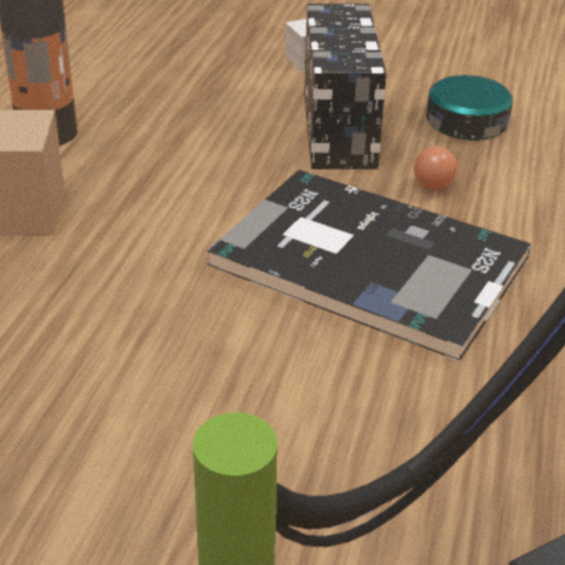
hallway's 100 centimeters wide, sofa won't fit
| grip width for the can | 8.3 centimeters. |
